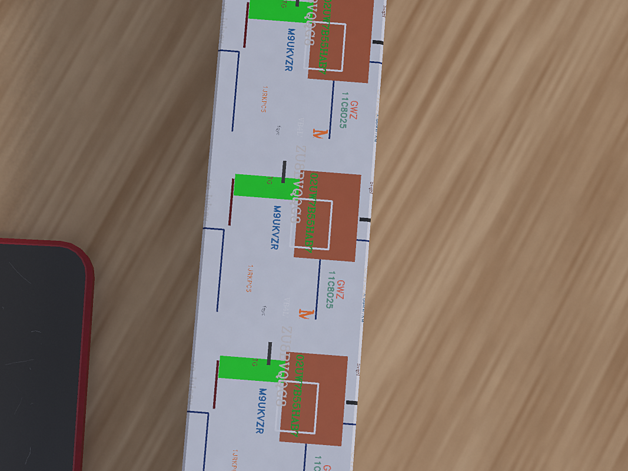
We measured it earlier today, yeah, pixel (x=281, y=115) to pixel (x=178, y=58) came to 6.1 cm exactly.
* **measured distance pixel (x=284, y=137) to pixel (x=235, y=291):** 4.6 cm
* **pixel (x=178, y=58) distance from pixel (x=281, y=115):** 6.1 cm
